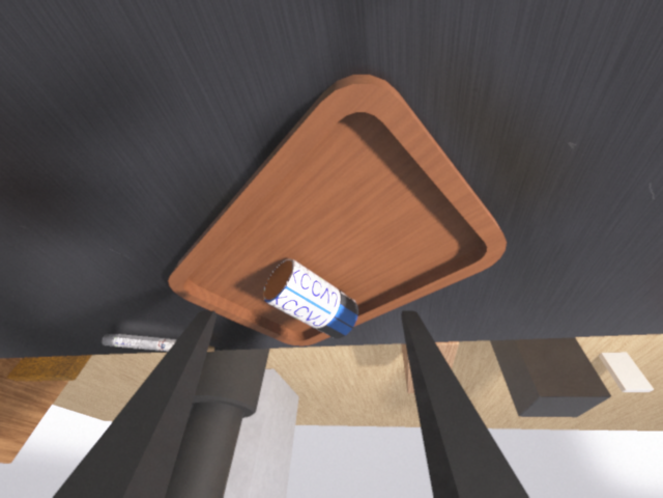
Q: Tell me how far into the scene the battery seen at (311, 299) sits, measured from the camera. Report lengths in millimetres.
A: 137 mm
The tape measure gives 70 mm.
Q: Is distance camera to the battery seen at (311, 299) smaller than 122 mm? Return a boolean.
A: true
